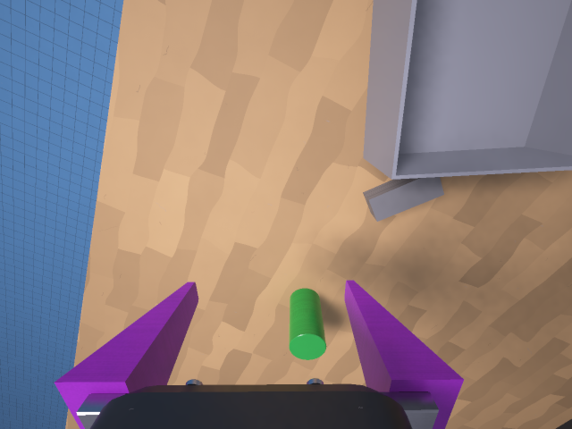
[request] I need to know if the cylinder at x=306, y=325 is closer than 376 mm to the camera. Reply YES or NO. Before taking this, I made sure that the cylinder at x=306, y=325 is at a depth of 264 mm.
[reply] YES
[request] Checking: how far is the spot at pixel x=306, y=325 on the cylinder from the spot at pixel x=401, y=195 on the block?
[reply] approx. 167 mm
